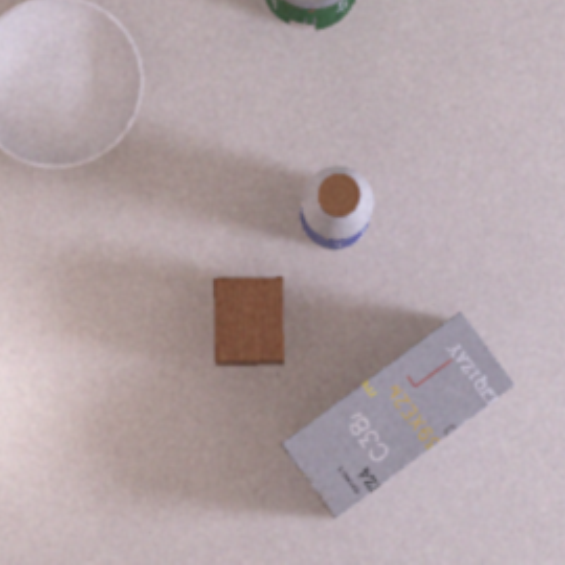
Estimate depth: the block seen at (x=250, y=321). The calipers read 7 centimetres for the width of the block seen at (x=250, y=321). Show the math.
Actual size = 7.0 cm (your figure)
Edge pixels: (214, 321), (283, 321)
Size in pixels = 283 - 214 = 69 px
Focal length: about 3100 px
Depth = focal length * actual size / size in pixels = 3100 * 7.0 / 69 = 314.5 cm
